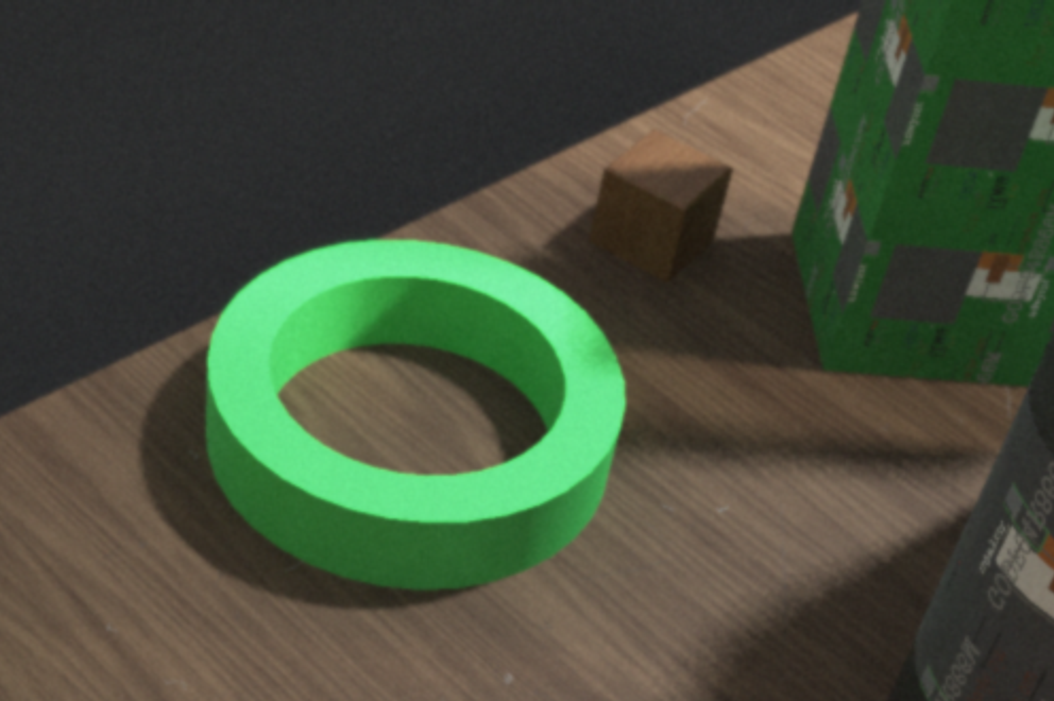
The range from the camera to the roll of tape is 0.443 m.
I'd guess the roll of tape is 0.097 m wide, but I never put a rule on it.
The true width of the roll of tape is 0.102 m.
